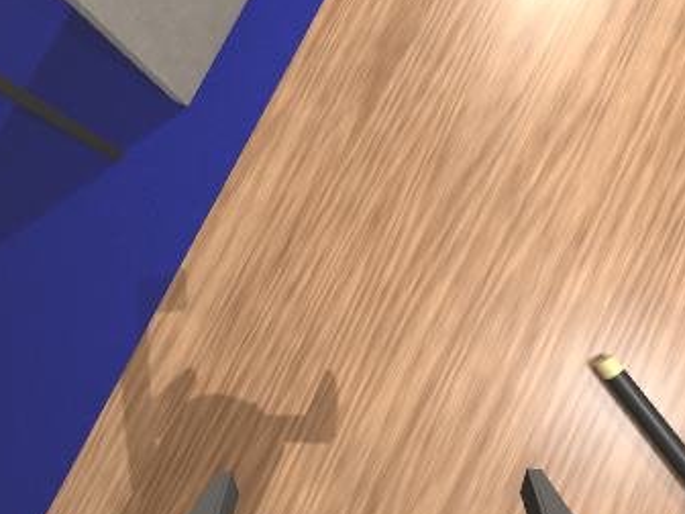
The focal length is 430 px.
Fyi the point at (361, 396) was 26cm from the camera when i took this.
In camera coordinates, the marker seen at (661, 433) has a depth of 20.6cm.
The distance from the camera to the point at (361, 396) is 26cm.
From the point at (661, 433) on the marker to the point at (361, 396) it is 16.1cm.
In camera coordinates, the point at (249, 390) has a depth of 27.9cm.
